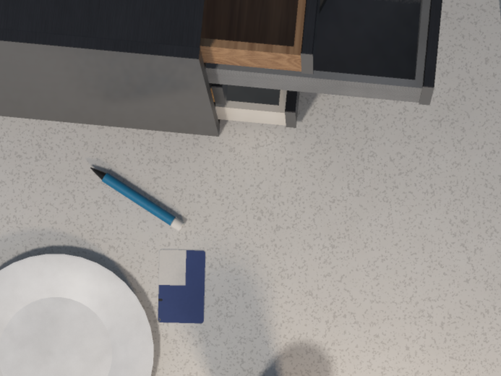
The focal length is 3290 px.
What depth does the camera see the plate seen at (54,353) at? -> 3.86m
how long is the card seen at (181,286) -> 0.09m
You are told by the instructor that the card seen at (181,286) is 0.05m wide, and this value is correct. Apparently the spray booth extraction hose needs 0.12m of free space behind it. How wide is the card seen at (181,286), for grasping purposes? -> 0.05m
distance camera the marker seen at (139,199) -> 3.67m
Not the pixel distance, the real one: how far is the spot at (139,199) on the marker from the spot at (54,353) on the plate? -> 0.2m
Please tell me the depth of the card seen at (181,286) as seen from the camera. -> 3.67m
